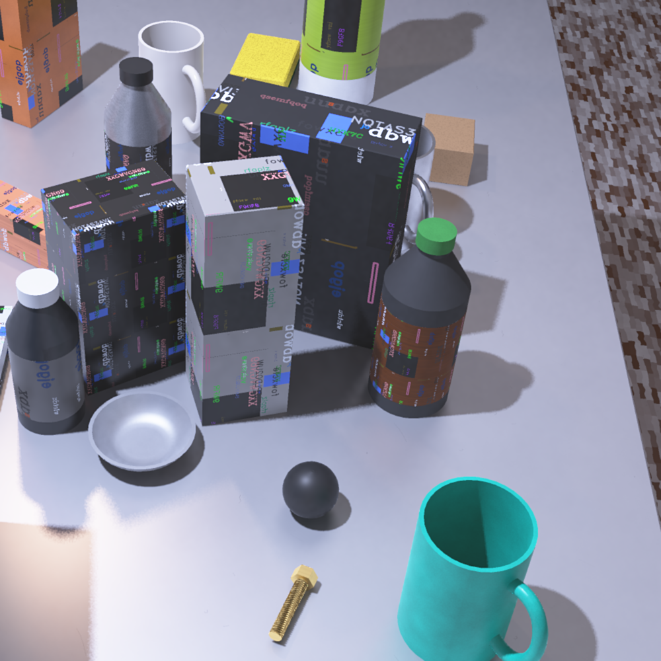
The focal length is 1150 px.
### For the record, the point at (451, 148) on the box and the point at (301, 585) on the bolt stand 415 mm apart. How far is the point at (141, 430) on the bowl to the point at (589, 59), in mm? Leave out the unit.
1896

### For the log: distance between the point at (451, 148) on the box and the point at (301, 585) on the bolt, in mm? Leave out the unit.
415

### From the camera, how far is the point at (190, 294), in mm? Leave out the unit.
675

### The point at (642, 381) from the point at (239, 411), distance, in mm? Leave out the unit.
1081

